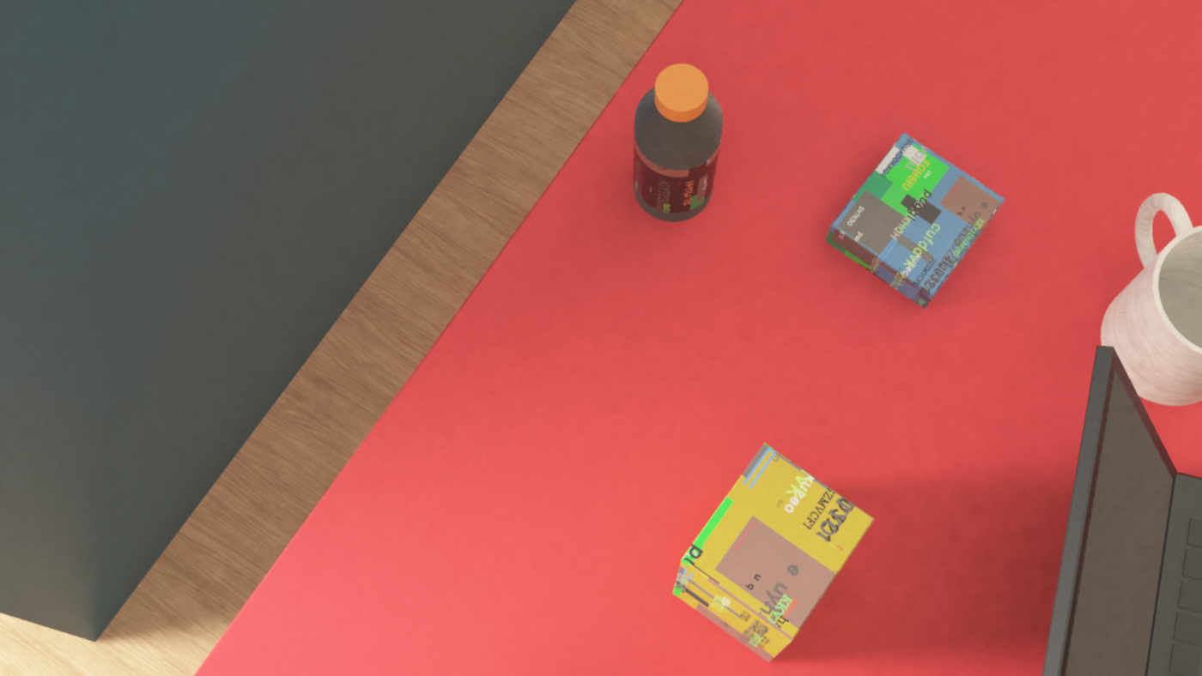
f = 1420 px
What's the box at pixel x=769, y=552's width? 6.8 centimeters.
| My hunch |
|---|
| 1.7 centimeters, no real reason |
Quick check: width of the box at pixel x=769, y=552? 6.8 centimeters.
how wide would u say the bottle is 5 centimeters.
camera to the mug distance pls 81.8 centimeters.
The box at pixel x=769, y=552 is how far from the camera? 72.6 centimeters.
